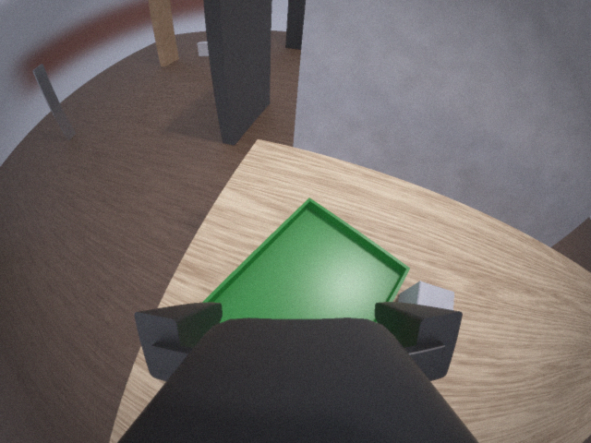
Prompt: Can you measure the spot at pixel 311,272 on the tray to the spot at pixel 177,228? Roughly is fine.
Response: About 90cm apart.

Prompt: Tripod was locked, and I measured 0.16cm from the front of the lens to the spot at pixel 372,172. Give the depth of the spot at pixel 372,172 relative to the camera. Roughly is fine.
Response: Roughly 35cm. The 0.16cm figure must have the wrong number or unit.

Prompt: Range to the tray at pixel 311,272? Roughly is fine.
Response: Around 25cm.

